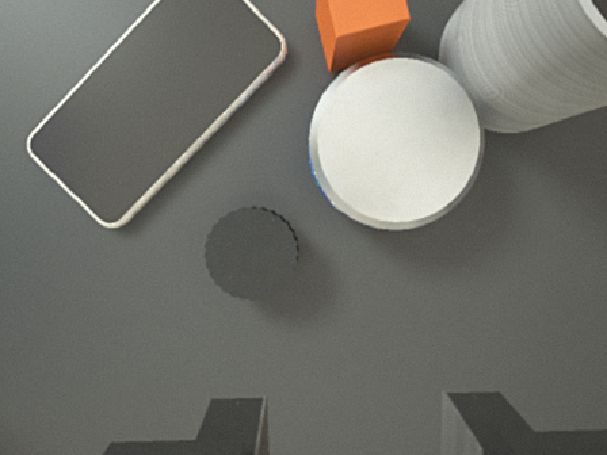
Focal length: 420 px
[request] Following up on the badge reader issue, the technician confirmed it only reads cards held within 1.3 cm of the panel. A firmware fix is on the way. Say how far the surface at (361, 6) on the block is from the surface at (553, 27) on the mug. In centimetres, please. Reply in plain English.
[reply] Somewhere around 7.8 cm.
